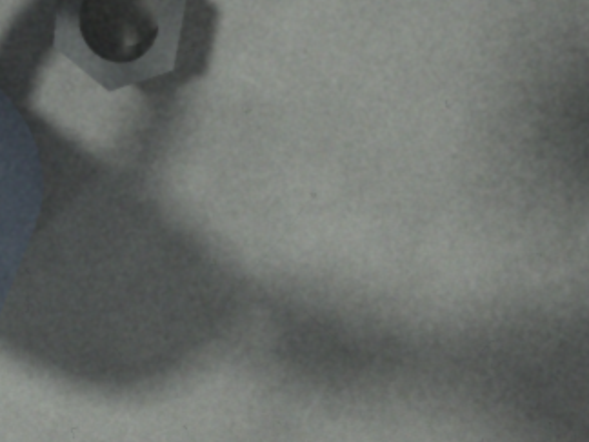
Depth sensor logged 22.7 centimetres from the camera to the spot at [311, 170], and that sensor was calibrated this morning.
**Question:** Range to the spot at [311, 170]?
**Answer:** 22.7 centimetres.

